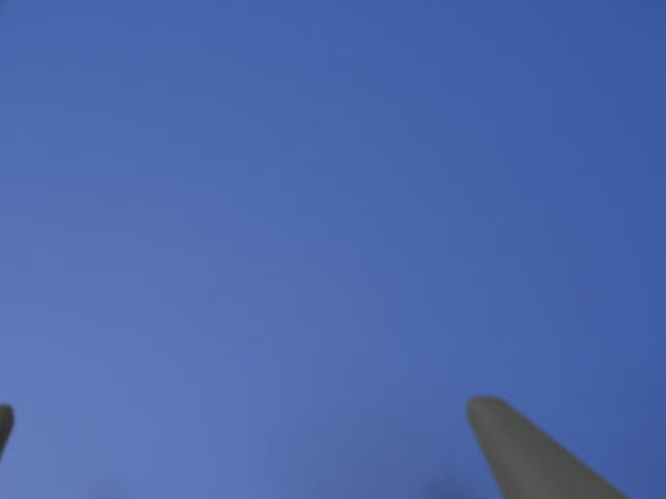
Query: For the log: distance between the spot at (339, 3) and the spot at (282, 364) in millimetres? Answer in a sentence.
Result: Going straight from the spot at (339, 3) to the spot at (282, 364) covers 102 millimeters.
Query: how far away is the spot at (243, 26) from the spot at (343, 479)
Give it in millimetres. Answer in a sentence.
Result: The 3D distance between the spot at (343, 479) and the spot at (243, 26) comes to 122 millimeters.
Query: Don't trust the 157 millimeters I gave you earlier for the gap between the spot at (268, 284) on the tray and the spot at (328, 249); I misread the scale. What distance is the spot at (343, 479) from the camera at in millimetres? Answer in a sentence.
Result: The depth of the spot at (343, 479) is 206 millimeters.
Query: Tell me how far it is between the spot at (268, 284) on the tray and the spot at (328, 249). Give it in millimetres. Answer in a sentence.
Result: The spot at (268, 284) on the tray and the spot at (328, 249) are 18 millimeters apart.
